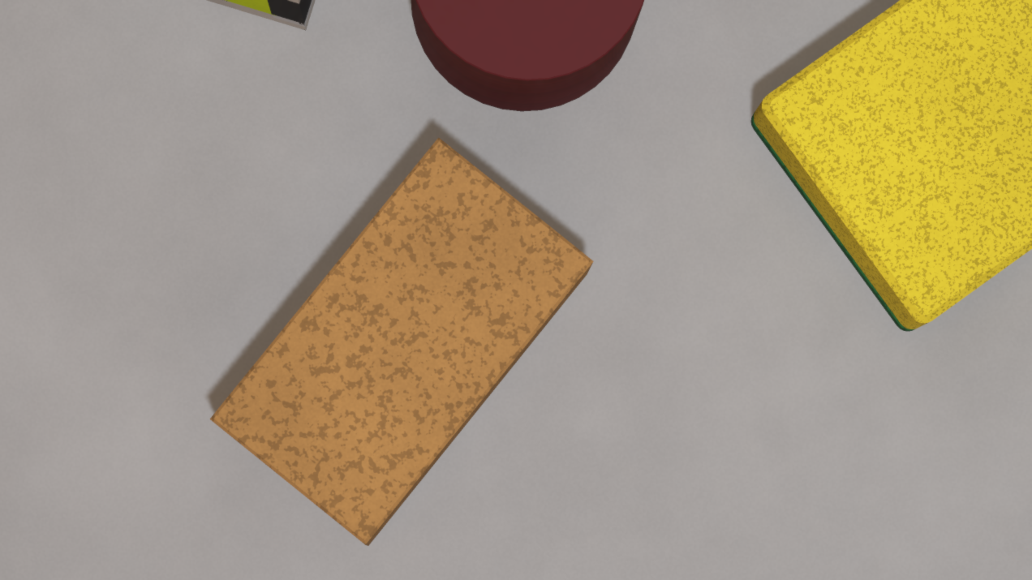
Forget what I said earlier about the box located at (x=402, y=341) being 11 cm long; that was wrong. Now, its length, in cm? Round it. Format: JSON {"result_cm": 9}
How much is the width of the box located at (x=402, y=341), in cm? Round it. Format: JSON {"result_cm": 5}
